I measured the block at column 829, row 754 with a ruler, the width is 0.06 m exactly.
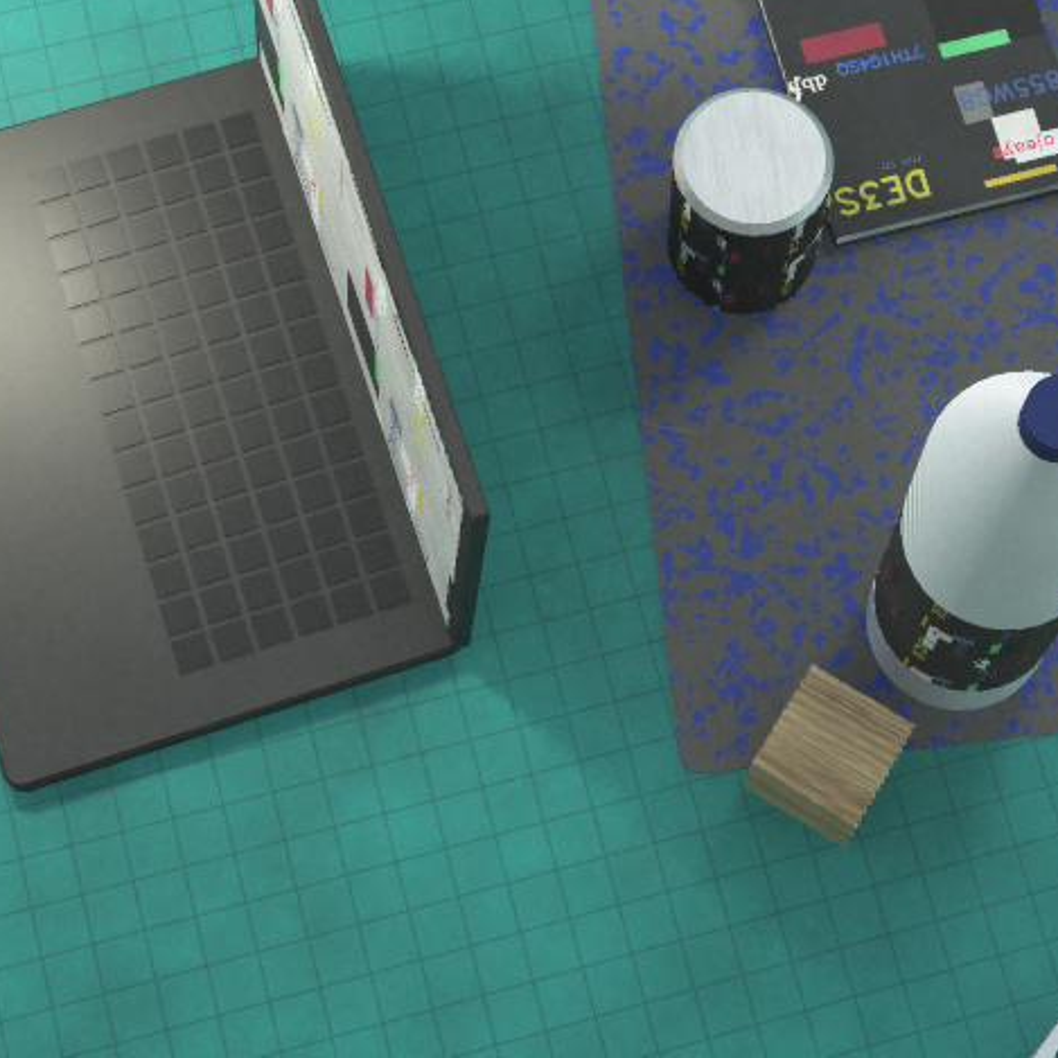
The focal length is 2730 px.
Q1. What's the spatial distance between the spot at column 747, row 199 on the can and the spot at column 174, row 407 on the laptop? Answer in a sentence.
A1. In the real scene, the spot at column 747, row 199 on the can and the spot at column 174, row 407 on the laptop are separated by 0.32 m, point to point.

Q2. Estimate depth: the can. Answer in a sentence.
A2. The can has a depth from the camera of 1.36 m.

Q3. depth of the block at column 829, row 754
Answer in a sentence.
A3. The z-distance from the camera to the block at column 829, row 754 is 1.35 m.

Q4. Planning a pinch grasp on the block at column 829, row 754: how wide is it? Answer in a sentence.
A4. Width-wise, the block at column 829, row 754 comes in at 0.06 m.

